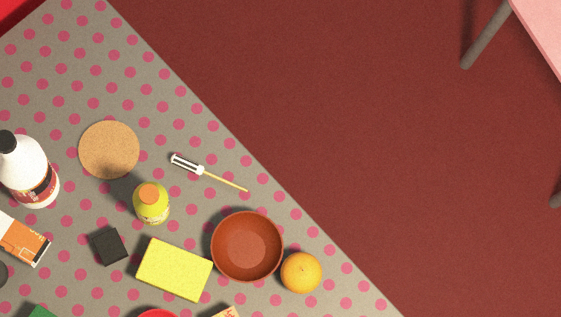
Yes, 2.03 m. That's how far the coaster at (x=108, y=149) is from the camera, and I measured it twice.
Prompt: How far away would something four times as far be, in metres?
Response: 8.12

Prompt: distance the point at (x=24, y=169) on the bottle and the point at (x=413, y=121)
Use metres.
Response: 1.32

